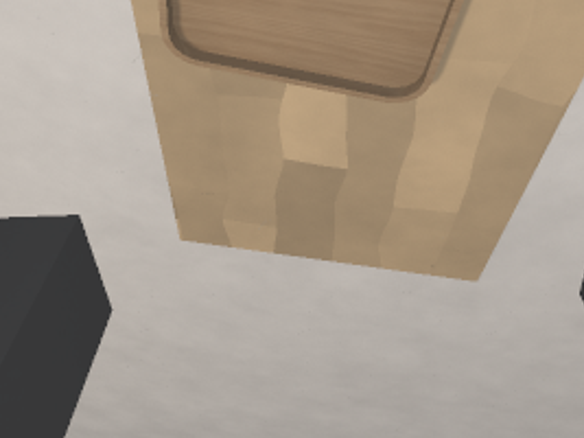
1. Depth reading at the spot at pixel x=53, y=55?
The distance between the lens and the spot at pixel x=53, y=55 is 330 mm.
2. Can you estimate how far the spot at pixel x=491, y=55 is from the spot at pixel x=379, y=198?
From the spot at pixel x=379, y=198 to the spot at pixel x=491, y=55 it is 139 mm.
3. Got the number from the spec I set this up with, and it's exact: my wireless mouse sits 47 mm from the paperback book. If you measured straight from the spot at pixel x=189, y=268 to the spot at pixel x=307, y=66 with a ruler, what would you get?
Taking depth into account, the spot at pixel x=189, y=268 and the spot at pixel x=307, y=66 are 265 mm apart.
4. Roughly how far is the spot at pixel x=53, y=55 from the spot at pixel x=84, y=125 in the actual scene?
A straight line from the spot at pixel x=53, y=55 to the spot at pixel x=84, y=125 would be 59 mm long.
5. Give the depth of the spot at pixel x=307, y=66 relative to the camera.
The depth of the spot at pixel x=307, y=66 is 300 mm.
